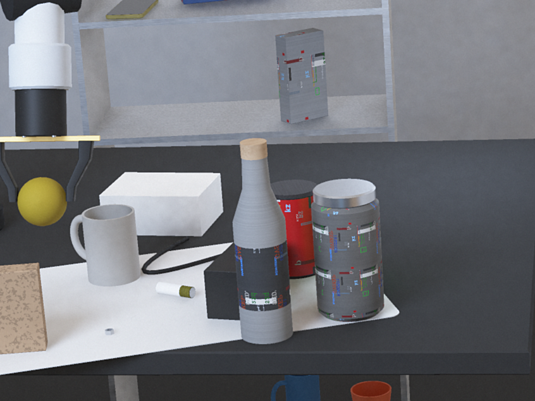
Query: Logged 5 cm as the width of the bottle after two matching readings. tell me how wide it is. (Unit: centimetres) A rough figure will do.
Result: 5 cm
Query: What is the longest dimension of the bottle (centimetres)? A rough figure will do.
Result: 20 cm
